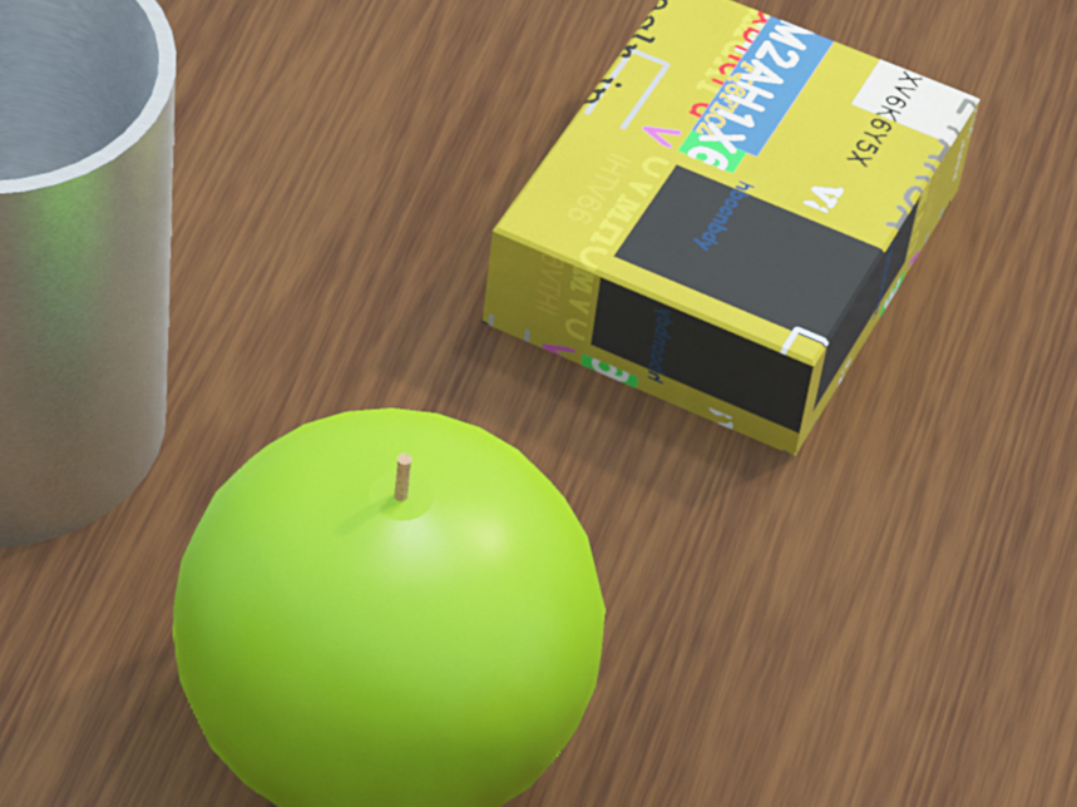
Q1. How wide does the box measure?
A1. 77 millimeters

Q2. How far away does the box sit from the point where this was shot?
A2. 814 millimeters

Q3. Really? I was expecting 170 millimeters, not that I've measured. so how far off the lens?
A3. 814 millimeters

